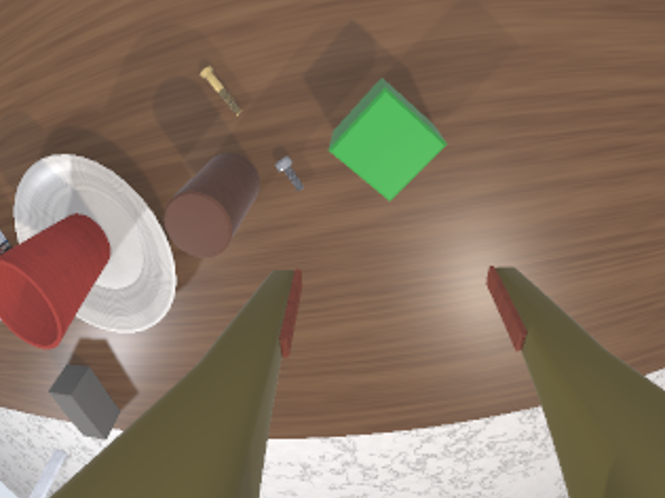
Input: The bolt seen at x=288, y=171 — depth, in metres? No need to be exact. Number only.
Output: 0.24
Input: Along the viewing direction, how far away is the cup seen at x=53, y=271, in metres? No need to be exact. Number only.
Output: 0.21
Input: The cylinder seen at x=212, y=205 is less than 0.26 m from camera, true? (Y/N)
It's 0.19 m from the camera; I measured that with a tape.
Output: Y
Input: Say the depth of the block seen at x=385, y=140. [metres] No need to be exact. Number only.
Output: 0.19
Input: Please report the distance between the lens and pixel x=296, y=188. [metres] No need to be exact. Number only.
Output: 0.24
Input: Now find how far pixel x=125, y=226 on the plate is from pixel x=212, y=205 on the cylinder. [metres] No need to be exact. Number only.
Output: 0.12
